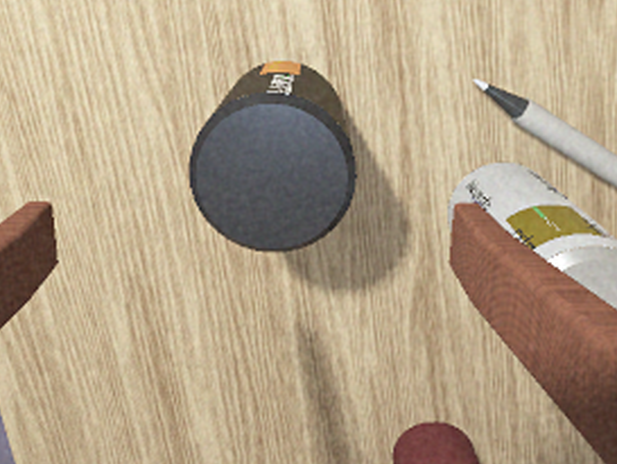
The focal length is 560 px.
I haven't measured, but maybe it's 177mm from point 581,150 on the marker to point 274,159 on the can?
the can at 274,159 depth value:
237mm
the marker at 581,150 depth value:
332mm
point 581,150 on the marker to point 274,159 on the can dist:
199mm
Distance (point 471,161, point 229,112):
182mm
